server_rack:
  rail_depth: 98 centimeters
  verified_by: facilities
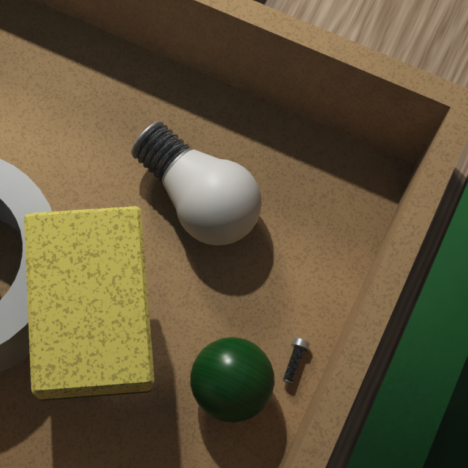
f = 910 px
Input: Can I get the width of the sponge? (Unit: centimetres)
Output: 5.5 centimeters
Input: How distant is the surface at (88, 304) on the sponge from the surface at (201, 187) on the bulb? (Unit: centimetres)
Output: 9.5 centimeters
